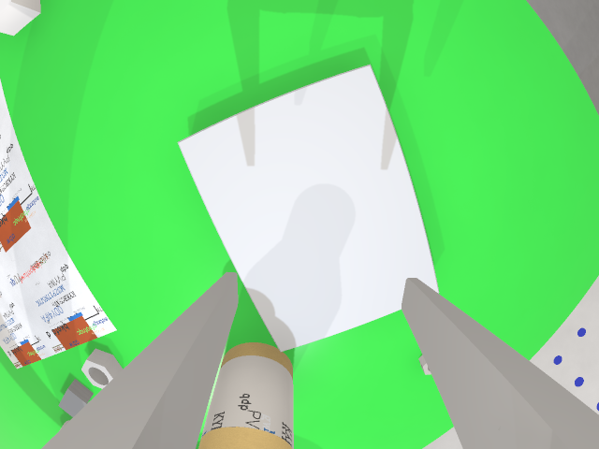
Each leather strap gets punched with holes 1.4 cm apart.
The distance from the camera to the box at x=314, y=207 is 16 cm.
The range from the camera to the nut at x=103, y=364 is 20 cm.
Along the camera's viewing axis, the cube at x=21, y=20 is 13 cm out.
